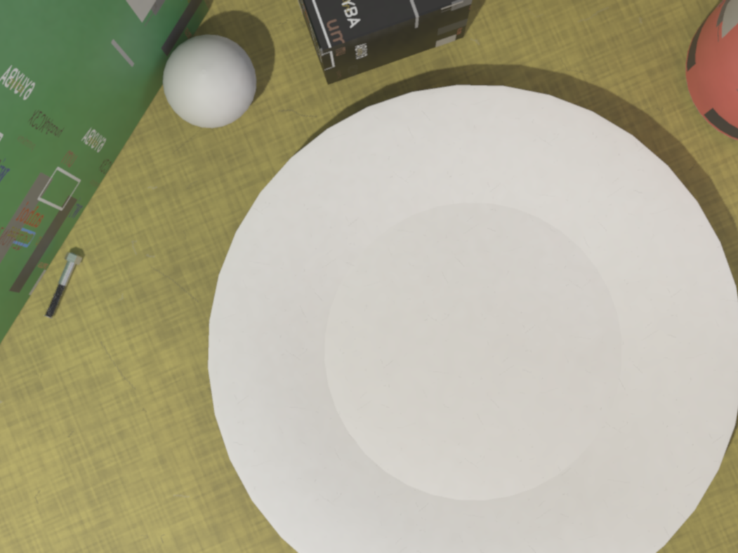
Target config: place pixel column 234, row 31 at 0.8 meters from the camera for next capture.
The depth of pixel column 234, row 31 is 0.63 meters.
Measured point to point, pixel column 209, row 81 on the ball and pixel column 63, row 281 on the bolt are 0.11 meters apart.
